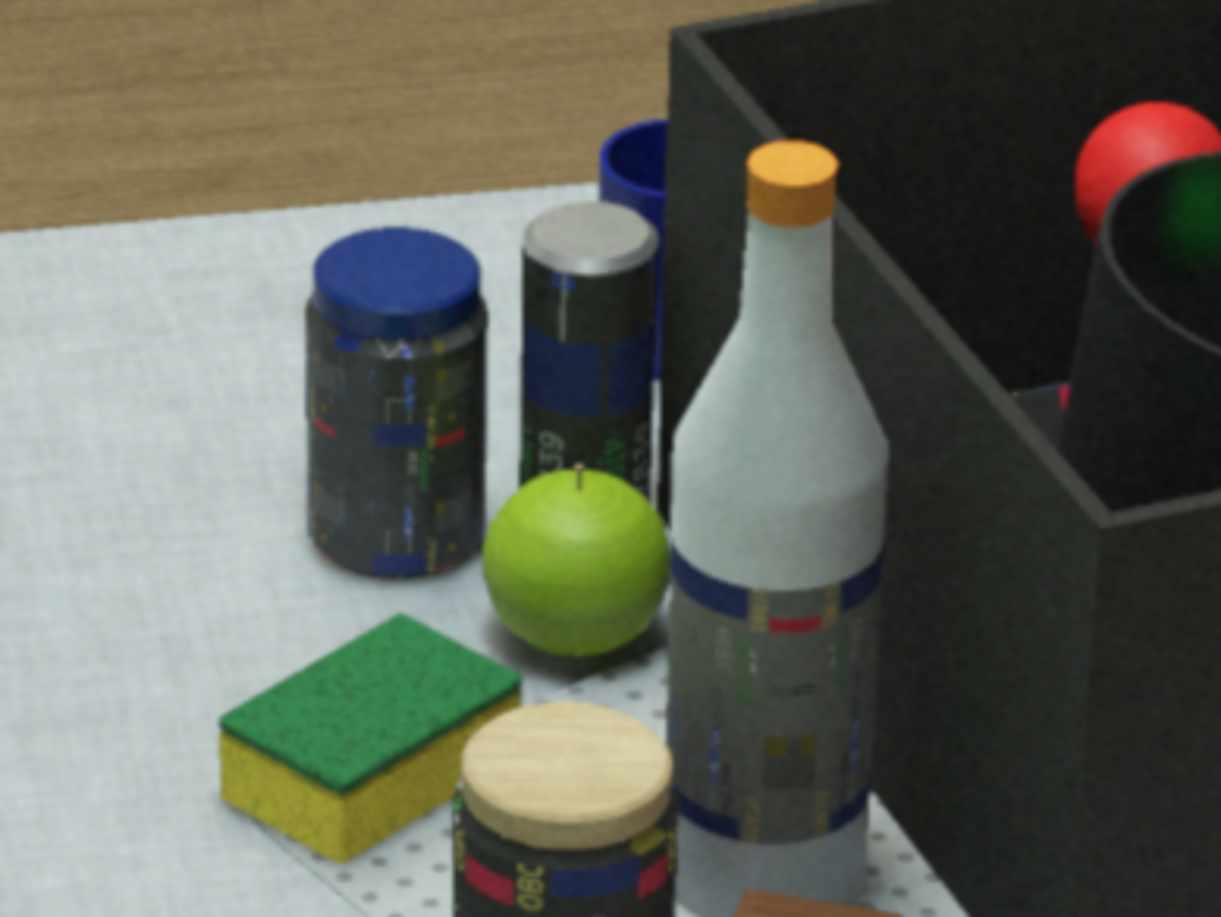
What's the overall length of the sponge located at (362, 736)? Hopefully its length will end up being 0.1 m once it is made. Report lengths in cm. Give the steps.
Distance ≈ 250.4 cm
Edge pixels: (247, 809), (500, 663)
Size in the image = sqrt((500 - 247)^2 + (809 - 663)^2) = 292 px
Focal length ≈ 6690 px
Actual size = distance * size in the image / focal length = 250.4 * 292 / 6690 = 10.9 cm
